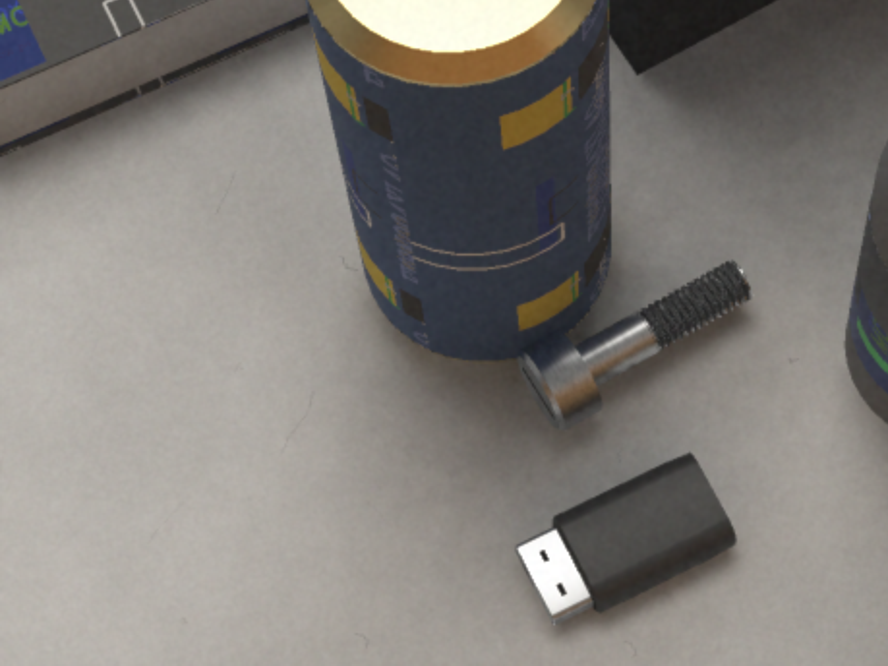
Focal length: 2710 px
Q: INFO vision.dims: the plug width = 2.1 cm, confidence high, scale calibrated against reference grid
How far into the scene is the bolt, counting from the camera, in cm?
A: 55.9
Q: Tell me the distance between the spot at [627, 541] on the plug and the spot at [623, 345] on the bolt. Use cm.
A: 4.1
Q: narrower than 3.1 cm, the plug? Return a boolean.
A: true
